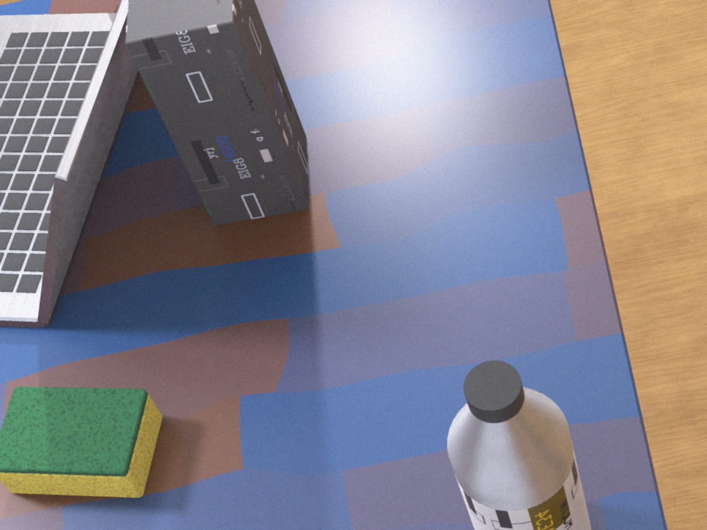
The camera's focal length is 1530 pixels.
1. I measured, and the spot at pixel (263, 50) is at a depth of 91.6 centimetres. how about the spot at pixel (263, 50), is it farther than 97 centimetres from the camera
No.
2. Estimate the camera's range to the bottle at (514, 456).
69.3 centimetres.
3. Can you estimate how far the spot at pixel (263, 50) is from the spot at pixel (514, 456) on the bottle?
33.5 centimetres.
